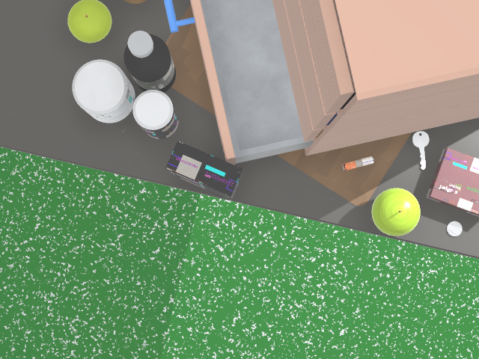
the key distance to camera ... 1.42 m
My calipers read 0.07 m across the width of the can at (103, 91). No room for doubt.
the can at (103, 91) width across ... 0.07 m
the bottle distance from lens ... 1.22 m
